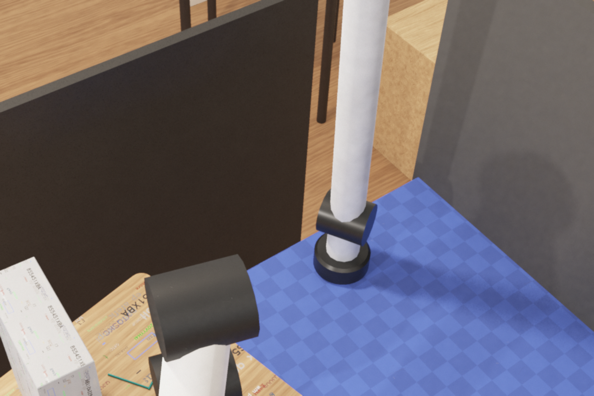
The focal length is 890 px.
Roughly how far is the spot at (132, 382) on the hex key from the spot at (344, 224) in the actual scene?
34.2 cm

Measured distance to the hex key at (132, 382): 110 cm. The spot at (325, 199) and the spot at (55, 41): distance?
174.8 cm

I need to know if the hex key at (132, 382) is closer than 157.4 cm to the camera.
yes

